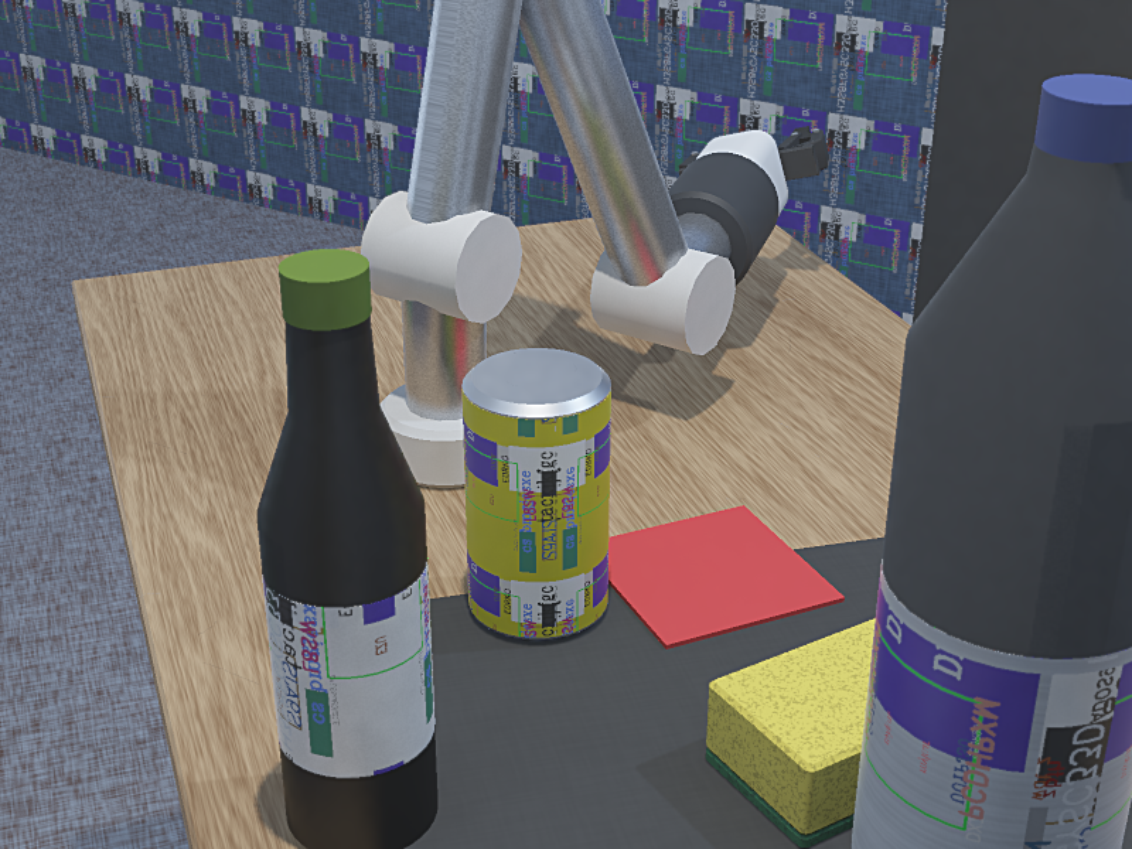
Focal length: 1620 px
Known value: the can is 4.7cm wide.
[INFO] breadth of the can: 4.7cm
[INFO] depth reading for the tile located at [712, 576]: 58.1cm
